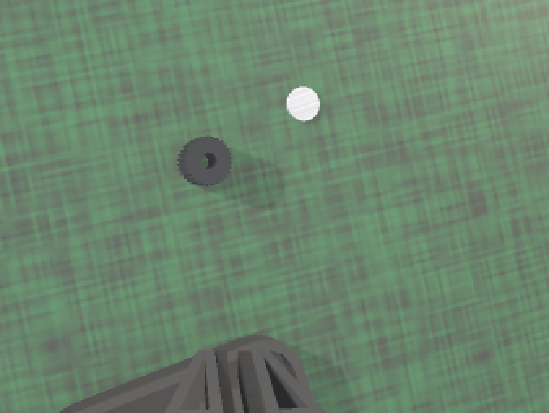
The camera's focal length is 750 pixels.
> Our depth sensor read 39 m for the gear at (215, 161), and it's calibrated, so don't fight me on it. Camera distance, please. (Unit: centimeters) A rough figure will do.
It looks closer to 39 cm, so I'd double-check that 39 m.
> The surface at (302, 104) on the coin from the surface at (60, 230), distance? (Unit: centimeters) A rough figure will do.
15 cm
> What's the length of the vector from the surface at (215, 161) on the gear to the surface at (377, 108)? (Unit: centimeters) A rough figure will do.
11 cm
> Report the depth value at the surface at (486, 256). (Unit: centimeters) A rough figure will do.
46 cm
